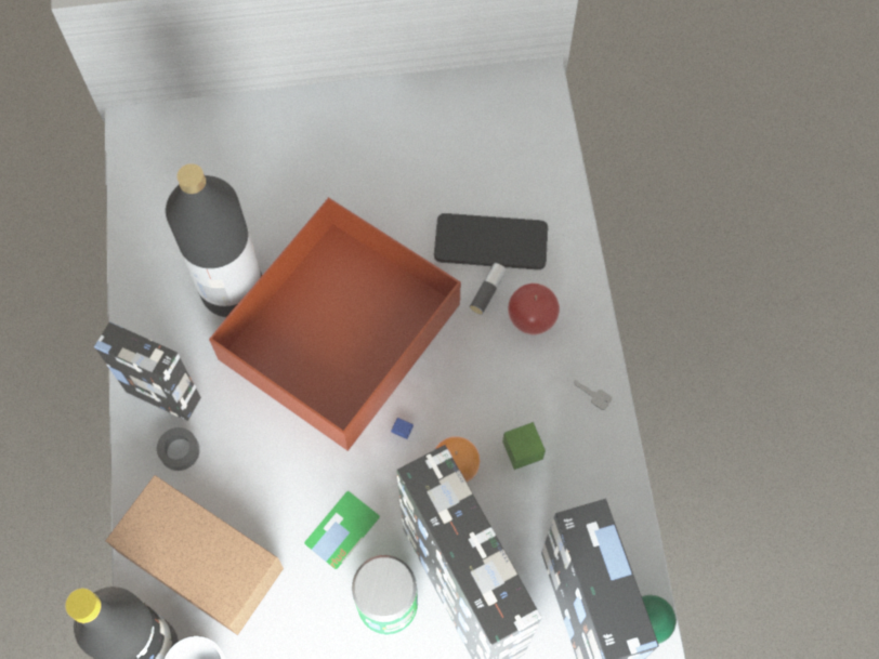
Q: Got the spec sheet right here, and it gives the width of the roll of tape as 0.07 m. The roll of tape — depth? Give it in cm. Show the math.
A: Physical span ≈ 7.0 cm, as given
Edge pixels: (157, 449), (199, 449)
Span in pixels = 199 − 157 = 42 px
Focal length ≈ 1230 px
Depth = focal length × physical span ÷ span in pixels = 1230 × 7.0 ÷ 42 = 205.0 cm
